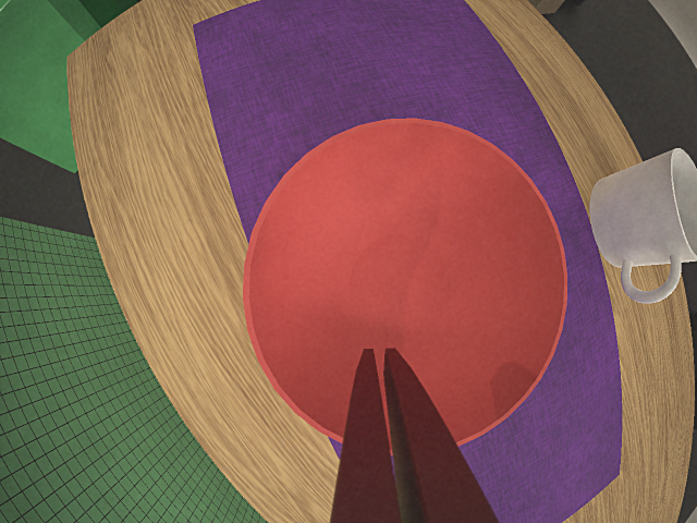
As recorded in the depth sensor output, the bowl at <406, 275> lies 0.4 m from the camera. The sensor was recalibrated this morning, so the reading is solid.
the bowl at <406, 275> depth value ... 0.4 m
